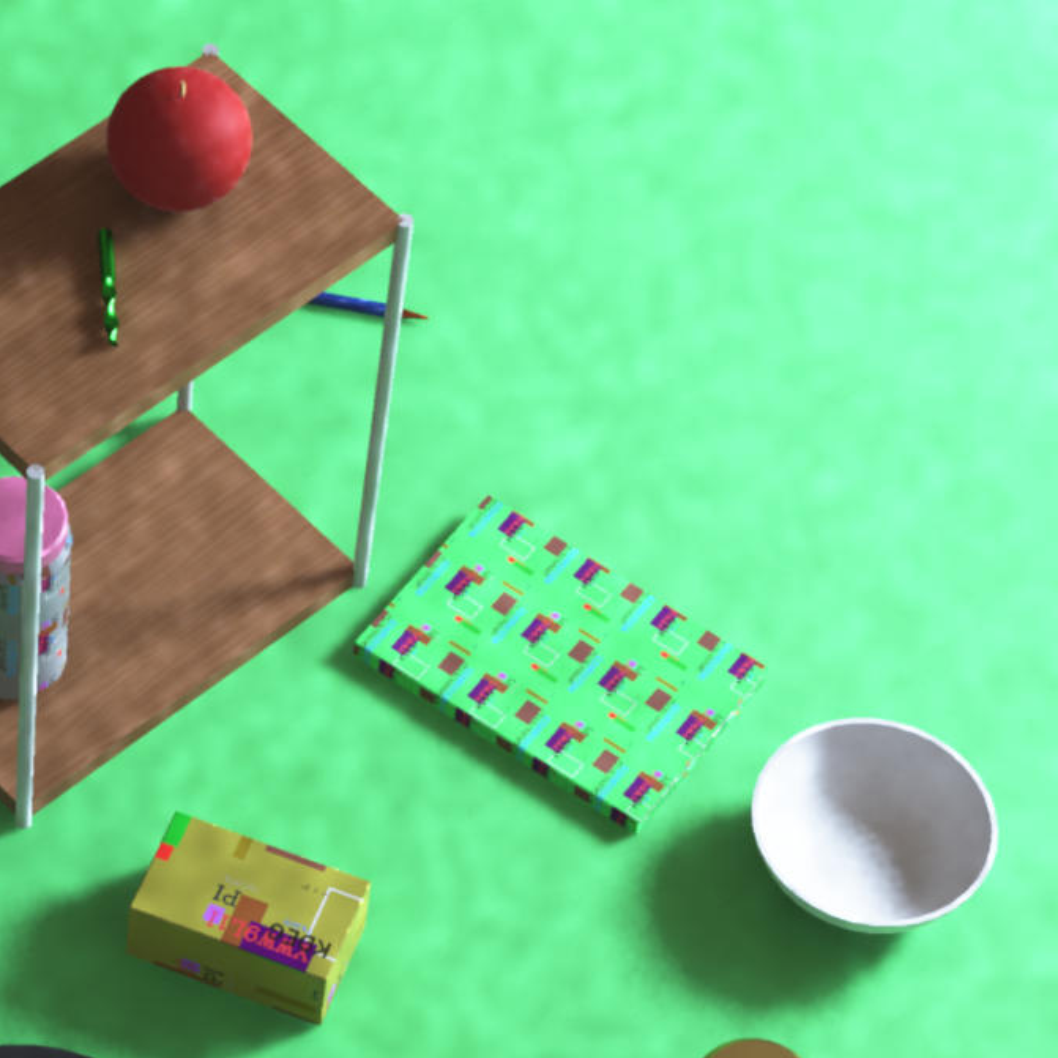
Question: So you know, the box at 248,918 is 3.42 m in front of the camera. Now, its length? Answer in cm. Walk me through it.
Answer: Distance ≈ 342.0 cm (given)
Opposite edges: (144, 878), (350, 956)
Size in pixels = √((350 - 144)² + (956 - 878)²) = 220 px
Focal length ≈ 5070 px
Actual size = distance × size in pixels / focal length = 342.0 × 220 / 5070 = 14.8 cm
